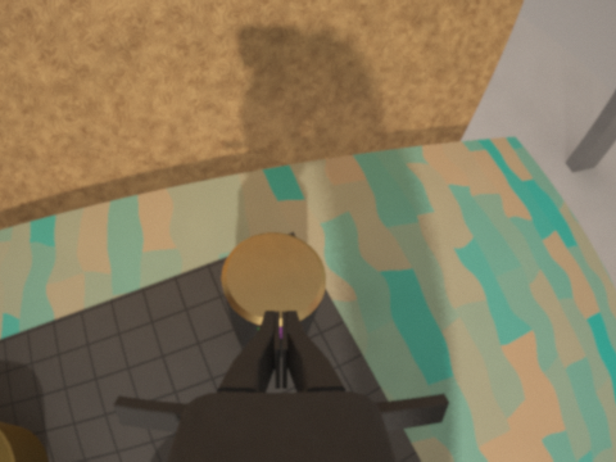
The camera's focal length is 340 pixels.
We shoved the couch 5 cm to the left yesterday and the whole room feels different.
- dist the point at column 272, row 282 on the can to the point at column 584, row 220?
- approximately 188 cm
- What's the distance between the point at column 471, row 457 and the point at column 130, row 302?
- approximately 39 cm
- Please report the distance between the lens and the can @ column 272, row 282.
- approximately 23 cm
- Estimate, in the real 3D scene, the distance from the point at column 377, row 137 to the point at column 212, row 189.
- approximately 37 cm
